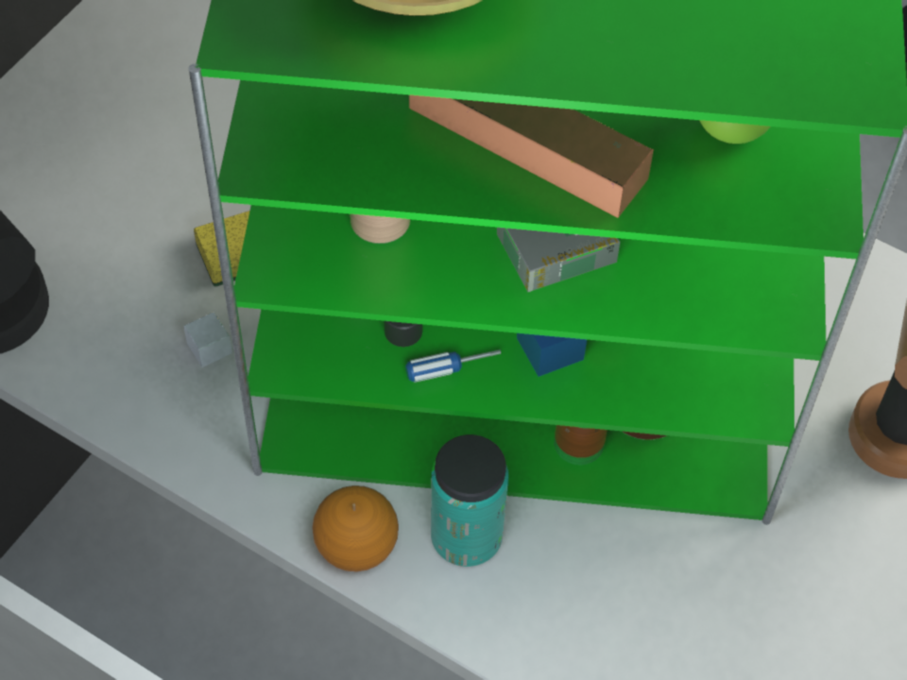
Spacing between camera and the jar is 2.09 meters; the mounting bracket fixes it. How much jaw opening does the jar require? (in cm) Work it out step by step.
Distance from the camera = 209.0 cm (as stated)
Opposite edges: (431, 499), (505, 502)
Span in pixels = √((505 − 431)² + (502 − 499)²) = 74 px
Focal length ≈ 1740 px
True span = distance from the camera × span in pixels ÷ focal length = 209.0 × 74 ÷ 1740 = 8.9 cm
